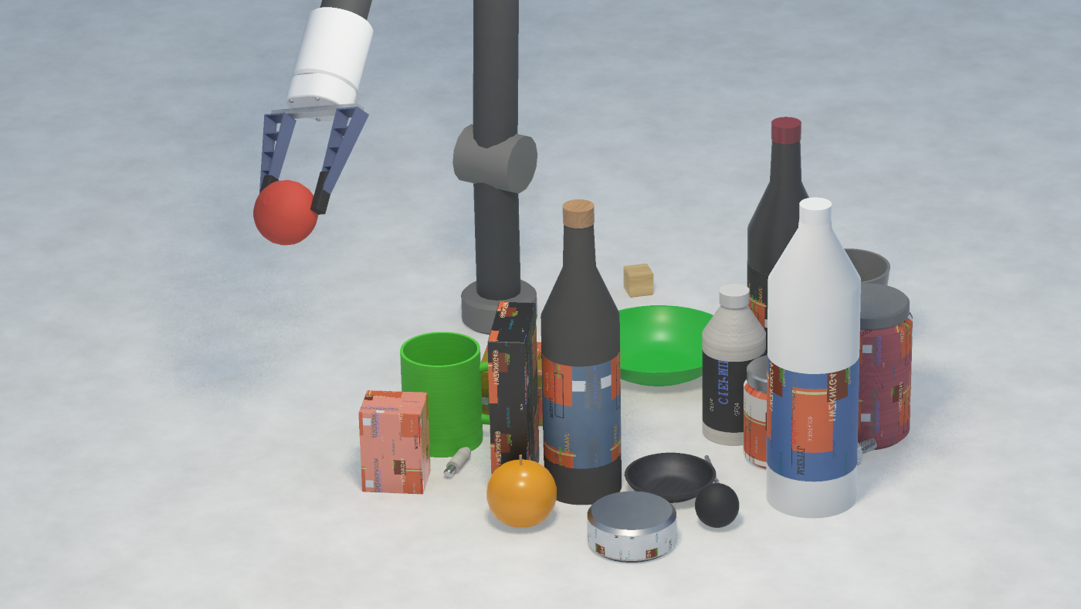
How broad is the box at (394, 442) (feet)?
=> 0.2 feet
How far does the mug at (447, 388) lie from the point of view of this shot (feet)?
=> 11.6 feet
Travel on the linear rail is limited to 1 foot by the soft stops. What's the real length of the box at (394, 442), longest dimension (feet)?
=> 0.3 feet
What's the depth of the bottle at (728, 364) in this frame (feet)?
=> 11.6 feet
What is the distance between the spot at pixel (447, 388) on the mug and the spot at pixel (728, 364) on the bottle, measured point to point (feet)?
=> 0.9 feet
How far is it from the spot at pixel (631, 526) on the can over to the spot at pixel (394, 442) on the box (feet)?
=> 0.9 feet
